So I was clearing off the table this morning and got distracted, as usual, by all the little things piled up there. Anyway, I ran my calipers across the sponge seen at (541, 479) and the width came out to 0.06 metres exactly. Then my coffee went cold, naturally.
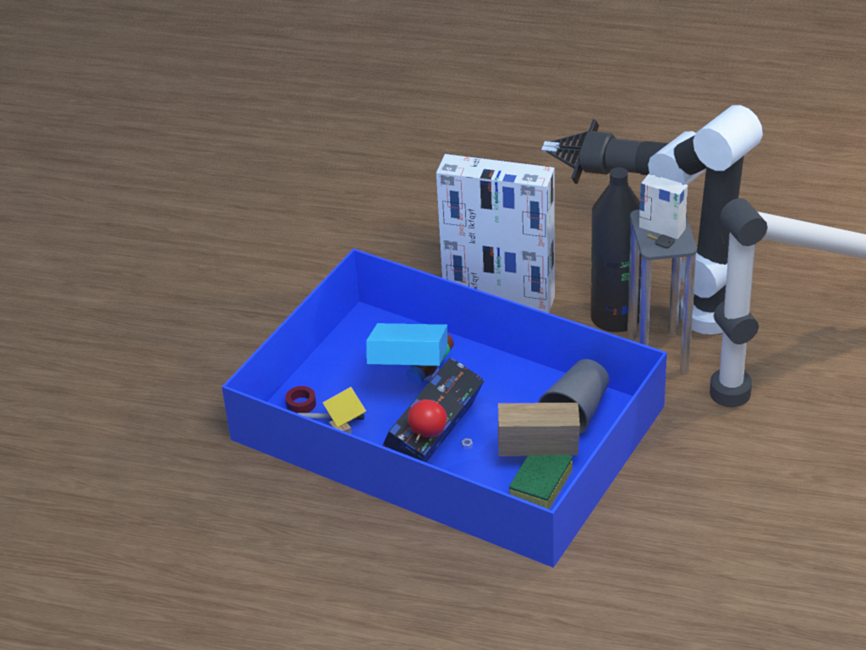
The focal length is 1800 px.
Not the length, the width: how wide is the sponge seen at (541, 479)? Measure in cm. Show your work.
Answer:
Real size = 6.0 cm (given)
Answer: 6.0 cm
